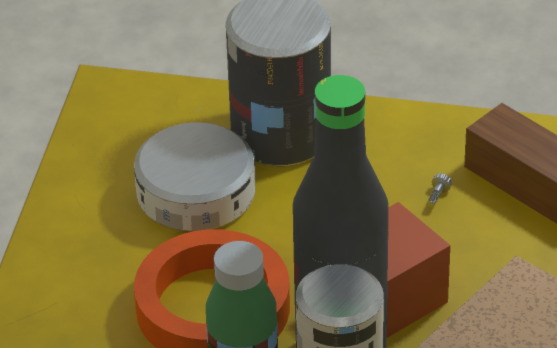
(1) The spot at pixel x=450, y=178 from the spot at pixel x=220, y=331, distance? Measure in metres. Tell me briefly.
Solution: Just about 0.29 meters.
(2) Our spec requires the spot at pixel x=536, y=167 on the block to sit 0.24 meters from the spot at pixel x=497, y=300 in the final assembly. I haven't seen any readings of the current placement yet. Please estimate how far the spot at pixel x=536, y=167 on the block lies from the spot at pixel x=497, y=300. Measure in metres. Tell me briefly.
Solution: Looks like 0.14 meters.
